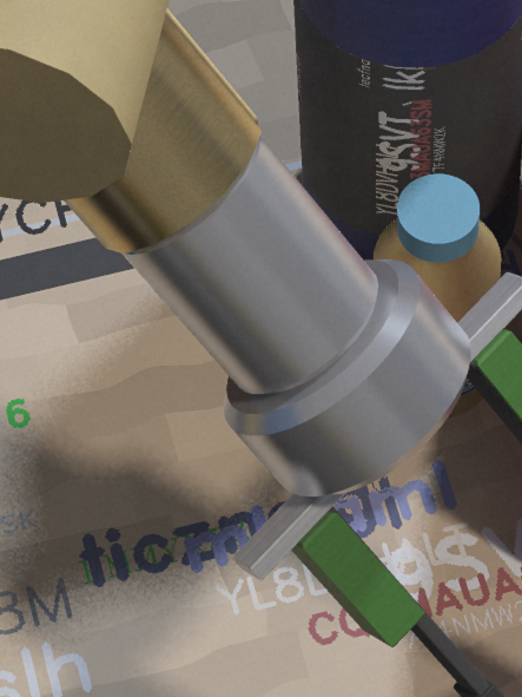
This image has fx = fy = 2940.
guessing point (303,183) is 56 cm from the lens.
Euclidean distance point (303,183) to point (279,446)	32 cm
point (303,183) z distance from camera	119 cm
